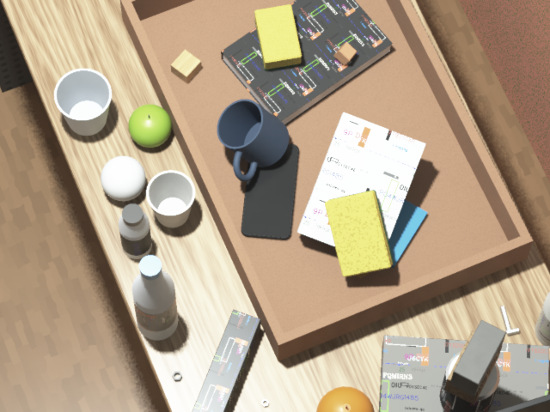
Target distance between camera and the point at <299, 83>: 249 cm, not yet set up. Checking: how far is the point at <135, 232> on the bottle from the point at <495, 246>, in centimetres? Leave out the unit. 52
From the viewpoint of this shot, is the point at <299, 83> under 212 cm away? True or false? false
